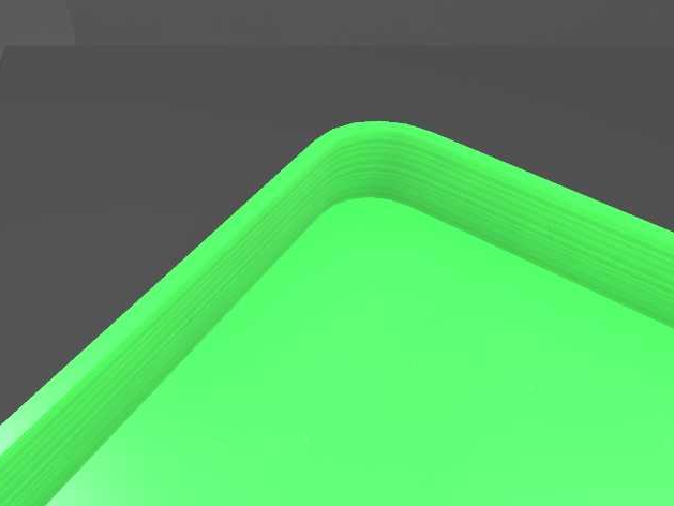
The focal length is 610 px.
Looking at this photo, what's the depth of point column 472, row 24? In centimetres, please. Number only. 61.8
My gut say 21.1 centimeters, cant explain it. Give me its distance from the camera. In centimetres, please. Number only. 61.8
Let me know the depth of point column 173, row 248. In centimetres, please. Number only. 25.6
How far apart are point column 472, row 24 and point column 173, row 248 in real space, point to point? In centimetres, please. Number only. 47.4
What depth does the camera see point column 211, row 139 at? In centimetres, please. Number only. 30.7
